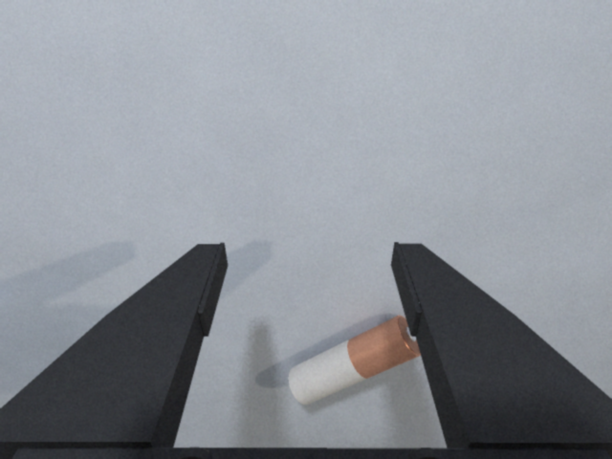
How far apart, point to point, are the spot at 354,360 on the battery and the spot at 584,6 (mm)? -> That's roughly 160 millimetres.
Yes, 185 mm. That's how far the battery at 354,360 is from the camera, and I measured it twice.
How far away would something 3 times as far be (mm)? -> That comes to 555 millimetres.
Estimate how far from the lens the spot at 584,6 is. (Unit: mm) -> 110 millimetres from the camera.
